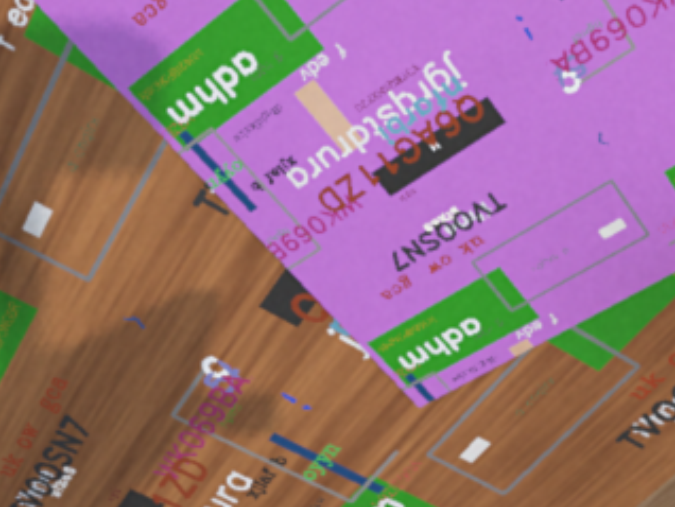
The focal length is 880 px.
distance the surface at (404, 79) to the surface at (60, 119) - 4.4 inches
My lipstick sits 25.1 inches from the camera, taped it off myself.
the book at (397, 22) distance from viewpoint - 9.9 inches
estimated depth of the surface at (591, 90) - 10 inches
